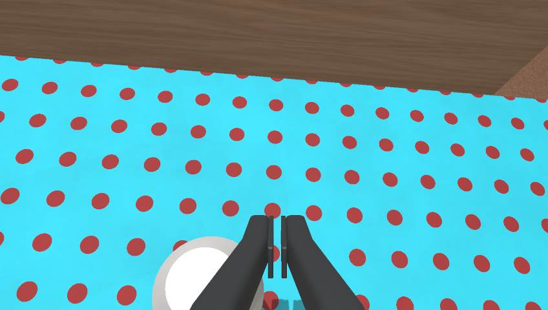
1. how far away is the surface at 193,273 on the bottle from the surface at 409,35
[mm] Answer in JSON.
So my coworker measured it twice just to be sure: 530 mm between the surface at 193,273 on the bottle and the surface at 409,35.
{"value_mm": 530}
